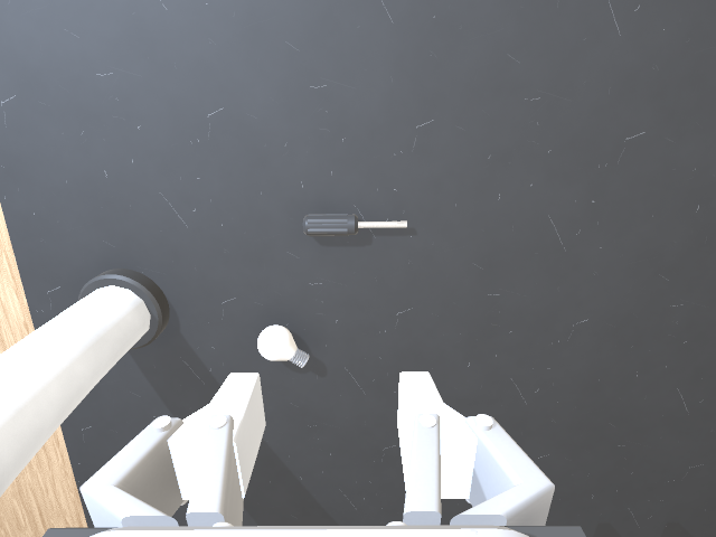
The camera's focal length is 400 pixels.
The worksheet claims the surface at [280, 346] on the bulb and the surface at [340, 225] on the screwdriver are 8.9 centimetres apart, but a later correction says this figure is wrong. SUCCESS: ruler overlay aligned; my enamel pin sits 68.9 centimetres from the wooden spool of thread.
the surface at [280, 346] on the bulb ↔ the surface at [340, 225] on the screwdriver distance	14.2 centimetres.
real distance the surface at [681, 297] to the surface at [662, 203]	11 centimetres.
